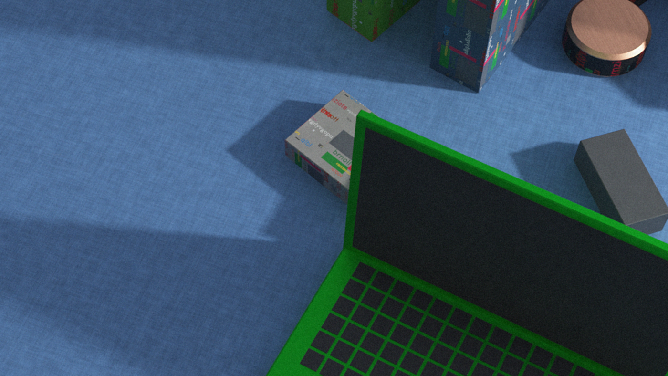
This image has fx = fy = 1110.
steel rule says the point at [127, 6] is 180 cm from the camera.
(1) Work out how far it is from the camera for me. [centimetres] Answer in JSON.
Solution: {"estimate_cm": 180}
